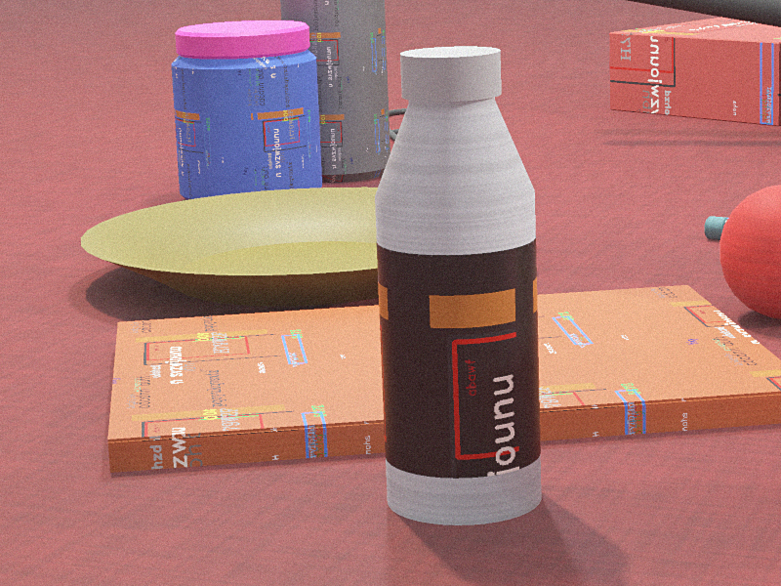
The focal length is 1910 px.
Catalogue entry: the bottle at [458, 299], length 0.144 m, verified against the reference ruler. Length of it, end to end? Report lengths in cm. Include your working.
Actual span = 14.4 cm, as given
No estimate is needed, so the answer is 14.4 cm.
